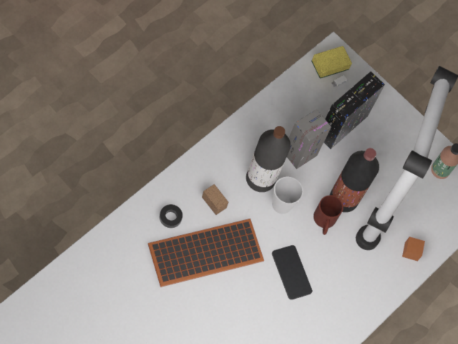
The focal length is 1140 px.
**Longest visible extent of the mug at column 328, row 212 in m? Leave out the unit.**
0.1

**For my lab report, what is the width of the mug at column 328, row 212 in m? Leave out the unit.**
0.07

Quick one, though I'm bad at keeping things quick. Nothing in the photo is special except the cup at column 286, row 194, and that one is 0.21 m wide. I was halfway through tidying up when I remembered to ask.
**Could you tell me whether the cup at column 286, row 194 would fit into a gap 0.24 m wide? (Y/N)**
Y.

